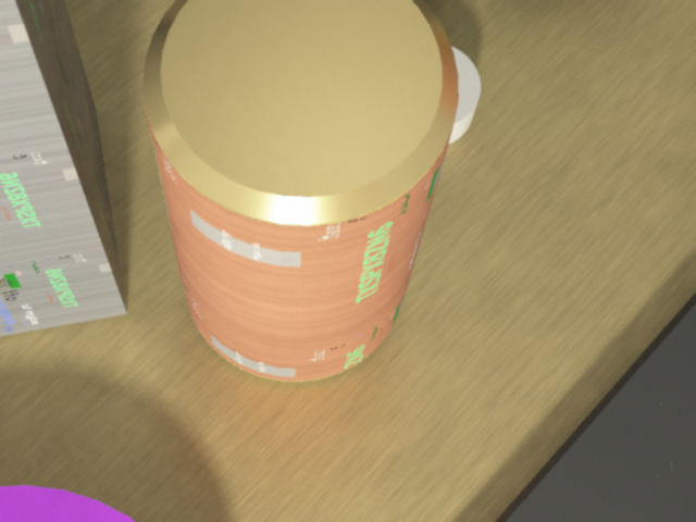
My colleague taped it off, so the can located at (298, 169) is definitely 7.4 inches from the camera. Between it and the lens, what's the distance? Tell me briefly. 7.4 inches, as you mentioned.
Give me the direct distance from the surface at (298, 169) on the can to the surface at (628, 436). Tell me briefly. Straight line: 4.6 inches.
